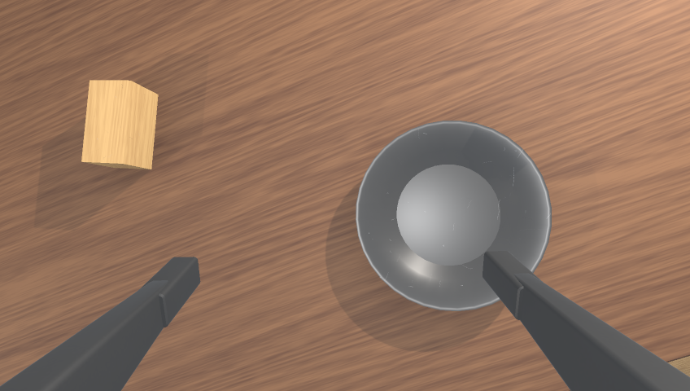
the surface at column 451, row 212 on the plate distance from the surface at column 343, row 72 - 160 mm
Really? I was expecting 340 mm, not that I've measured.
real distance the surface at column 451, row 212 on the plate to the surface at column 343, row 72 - 160 mm
